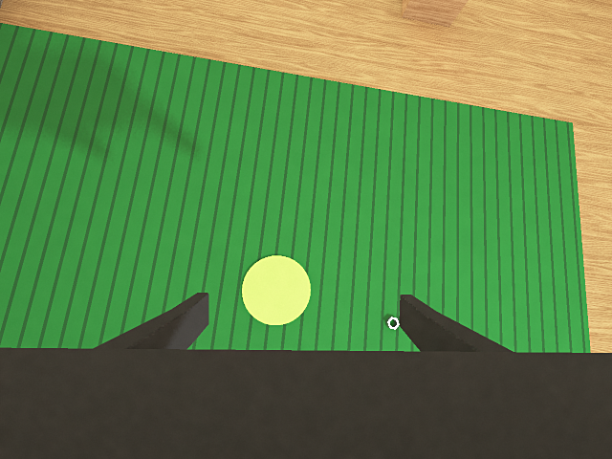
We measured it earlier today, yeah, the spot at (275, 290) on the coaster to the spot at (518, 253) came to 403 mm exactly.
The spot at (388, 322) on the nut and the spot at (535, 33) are 2032 mm apart.
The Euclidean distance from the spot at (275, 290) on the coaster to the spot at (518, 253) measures 403 mm.
